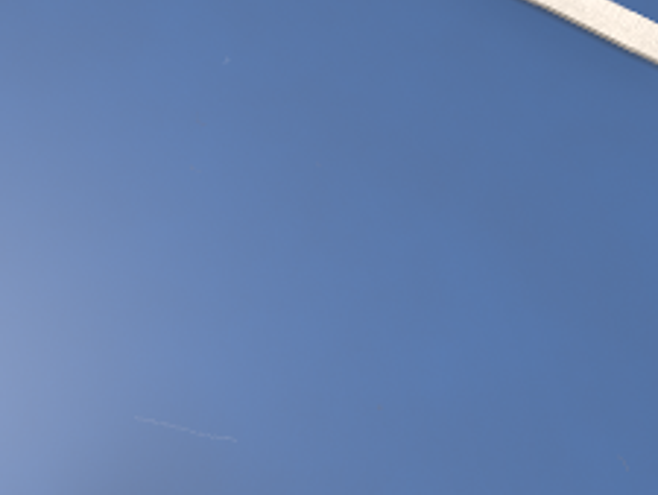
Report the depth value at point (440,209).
22.2 cm.
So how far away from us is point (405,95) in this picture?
23.3 cm.
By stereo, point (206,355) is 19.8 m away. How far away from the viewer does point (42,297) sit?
19.6 cm.
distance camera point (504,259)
22 cm.
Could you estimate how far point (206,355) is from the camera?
Roughly 19.8 cm. The 19.8 m figure must have the wrong number or unit.
